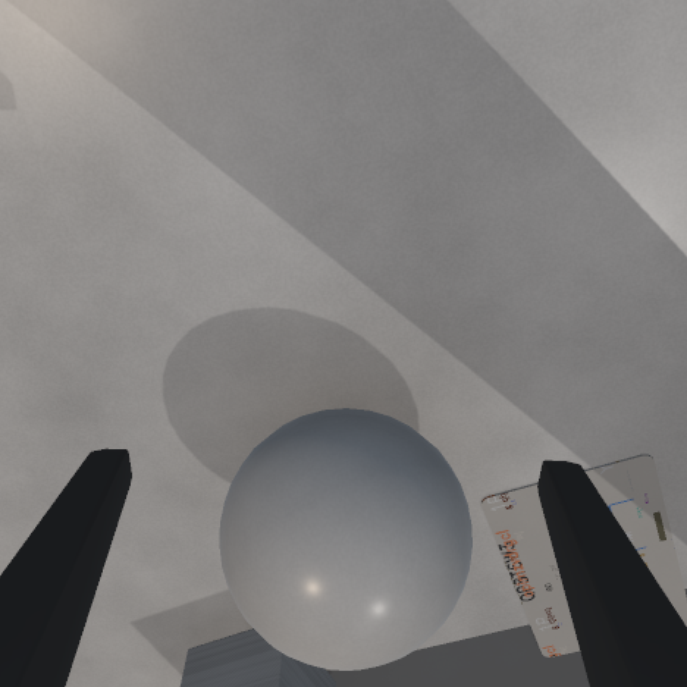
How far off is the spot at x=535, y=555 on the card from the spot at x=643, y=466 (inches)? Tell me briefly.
That's roughly 1.9 inches.

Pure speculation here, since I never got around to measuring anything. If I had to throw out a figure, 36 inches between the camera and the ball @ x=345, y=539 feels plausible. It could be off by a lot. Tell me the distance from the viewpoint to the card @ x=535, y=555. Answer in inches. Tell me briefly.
Roughly 9.9 inches from the viewpoint.

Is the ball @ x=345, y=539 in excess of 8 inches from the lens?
no

